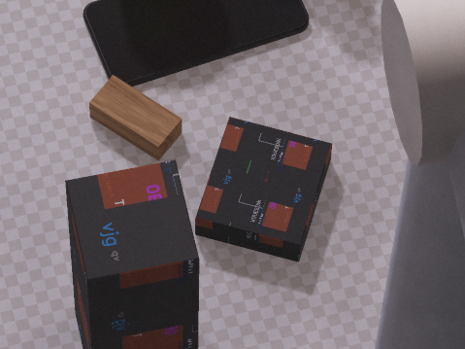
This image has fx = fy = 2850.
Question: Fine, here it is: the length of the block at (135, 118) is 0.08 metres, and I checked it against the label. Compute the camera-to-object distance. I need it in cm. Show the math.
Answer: Actual span ≈ 8.0 cm (your figure)
Opposite edges: (97, 92), (173, 141)
Span in the image = √((173 - 97)² + (141 - 92)²) = 90 px
Depth = focal length × actual span / span in the image = 2850 × 8.0 / 90 = 253.3 cm
